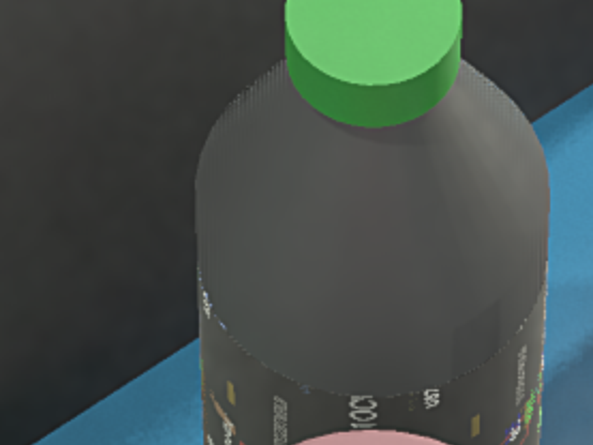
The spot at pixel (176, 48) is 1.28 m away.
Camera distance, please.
1.28 m
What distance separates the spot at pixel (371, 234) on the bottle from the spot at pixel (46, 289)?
0.13 m
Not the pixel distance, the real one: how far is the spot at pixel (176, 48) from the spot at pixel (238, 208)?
0.07 m
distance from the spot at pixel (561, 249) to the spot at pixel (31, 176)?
0.14 m
